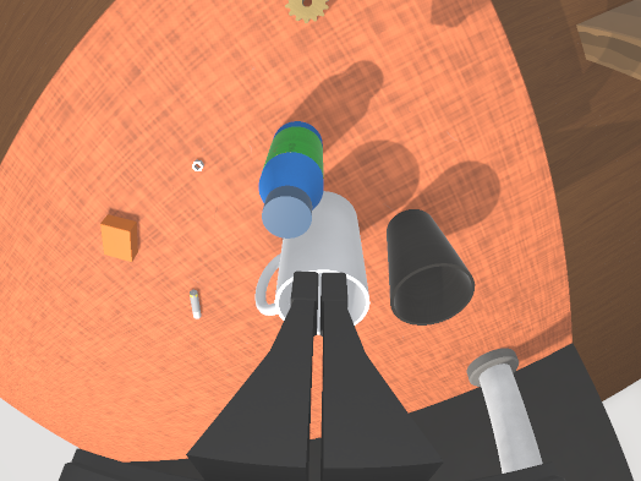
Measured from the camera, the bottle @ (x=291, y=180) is 8.5 inches away.
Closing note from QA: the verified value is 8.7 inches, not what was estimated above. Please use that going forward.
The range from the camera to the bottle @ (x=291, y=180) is 8.7 inches.
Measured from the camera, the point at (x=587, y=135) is 47.9 inches away.
